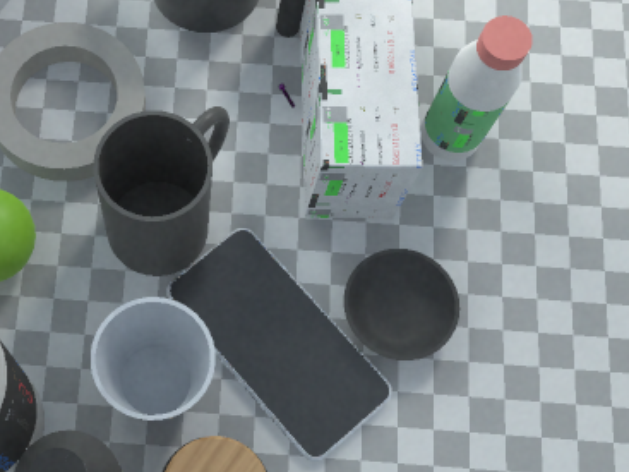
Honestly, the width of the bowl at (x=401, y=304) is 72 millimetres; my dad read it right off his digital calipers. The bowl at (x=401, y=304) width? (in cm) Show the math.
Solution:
Actual span = 7.2 cm (your figure)
No estimate is needed, so the answer is 7.2 cm.
